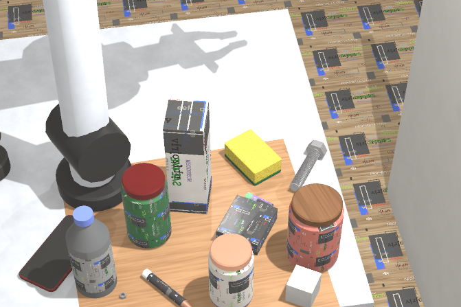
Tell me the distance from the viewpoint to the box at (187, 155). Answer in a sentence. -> Along the camera's viewing axis, the box at (187, 155) is 155 cm out.
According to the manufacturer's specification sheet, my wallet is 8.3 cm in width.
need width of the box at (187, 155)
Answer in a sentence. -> The box at (187, 155) measures 7 cm across.
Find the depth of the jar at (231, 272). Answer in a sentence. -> Measured from the camera, the jar at (231, 272) is 147 cm away.
